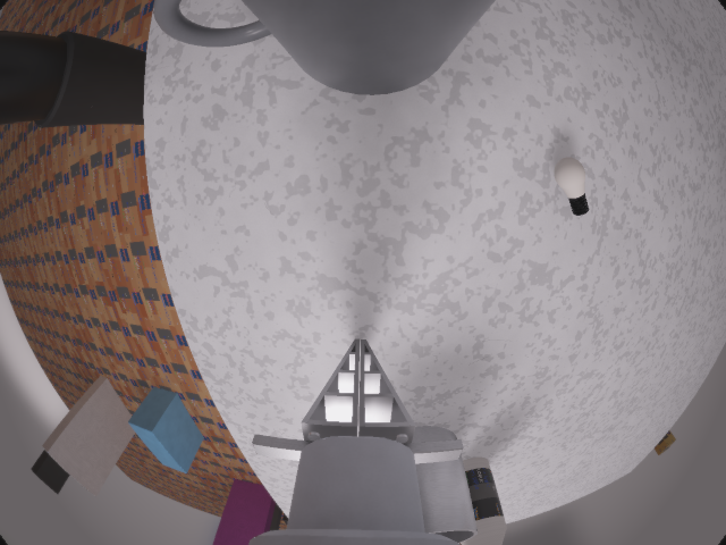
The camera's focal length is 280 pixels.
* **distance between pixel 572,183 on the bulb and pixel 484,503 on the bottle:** 28.5 cm
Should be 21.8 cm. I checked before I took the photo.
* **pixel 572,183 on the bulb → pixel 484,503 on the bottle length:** 21.8 cm
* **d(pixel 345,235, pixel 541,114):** 10.5 cm
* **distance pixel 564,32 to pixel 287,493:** 42.3 cm
